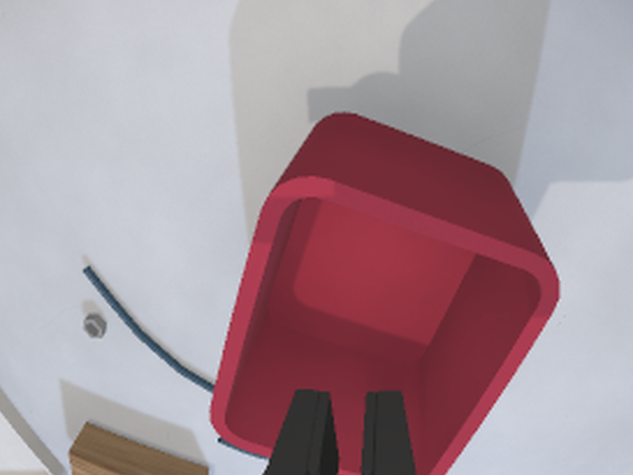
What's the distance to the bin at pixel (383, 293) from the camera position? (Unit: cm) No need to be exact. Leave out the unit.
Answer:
19
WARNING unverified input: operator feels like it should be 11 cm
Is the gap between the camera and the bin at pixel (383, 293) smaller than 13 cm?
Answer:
Nope
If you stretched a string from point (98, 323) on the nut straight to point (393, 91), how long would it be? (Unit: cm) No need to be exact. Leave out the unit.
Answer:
16
